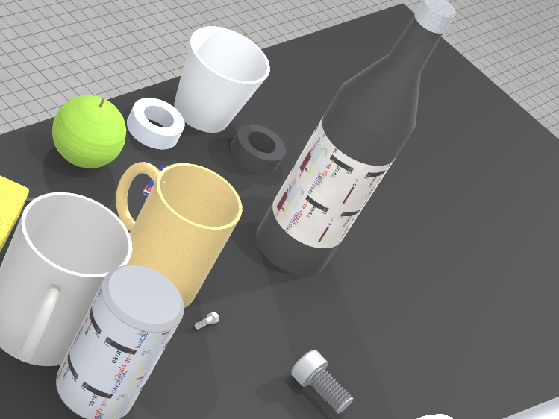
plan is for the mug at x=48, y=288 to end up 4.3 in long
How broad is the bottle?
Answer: 2.9 in
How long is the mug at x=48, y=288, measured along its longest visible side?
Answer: 5.5 in
